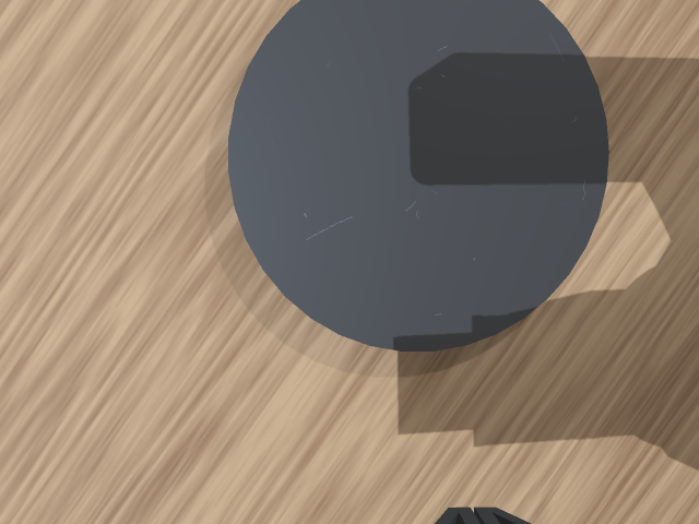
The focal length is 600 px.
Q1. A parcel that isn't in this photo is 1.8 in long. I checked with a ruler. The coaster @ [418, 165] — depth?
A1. 5.7 in

